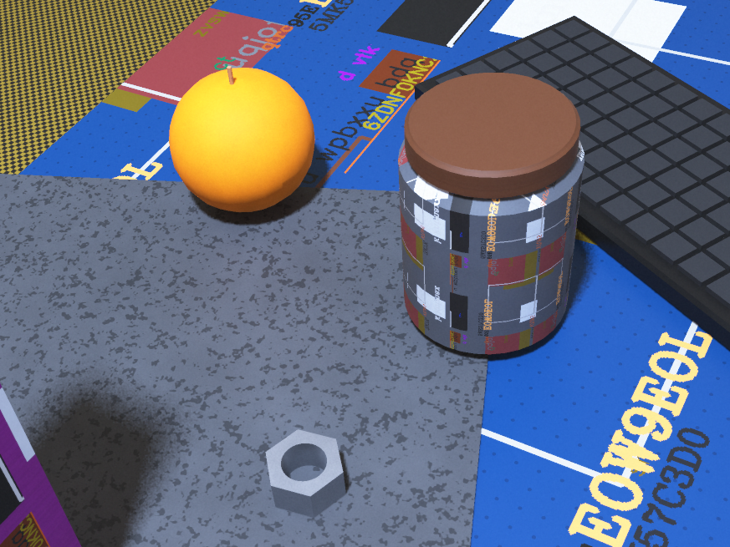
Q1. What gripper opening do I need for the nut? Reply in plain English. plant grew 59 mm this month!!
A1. The physical width of the nut comes out to 31 mm.

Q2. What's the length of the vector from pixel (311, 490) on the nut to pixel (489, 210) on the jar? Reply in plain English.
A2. The vector from pixel (311, 490) on the nut to pixel (489, 210) on the jar has a length of 142 mm.

